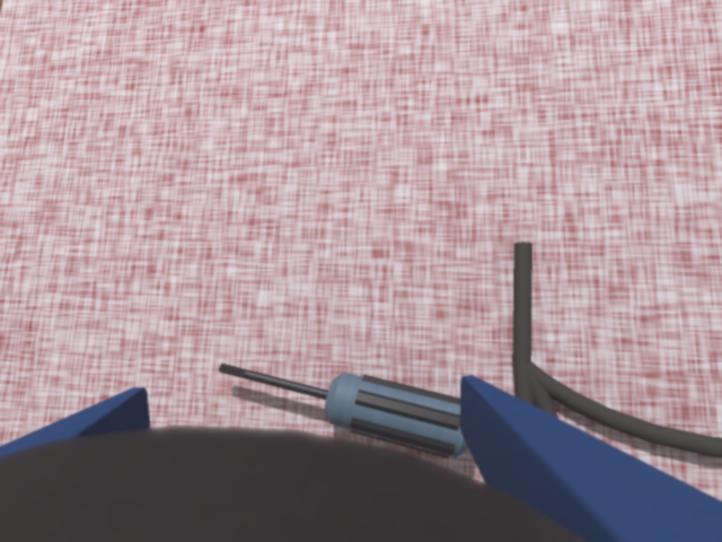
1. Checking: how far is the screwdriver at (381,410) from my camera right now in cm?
13.4 cm.
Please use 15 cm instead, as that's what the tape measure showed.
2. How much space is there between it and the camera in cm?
15 cm.
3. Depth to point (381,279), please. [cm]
17.8 cm.
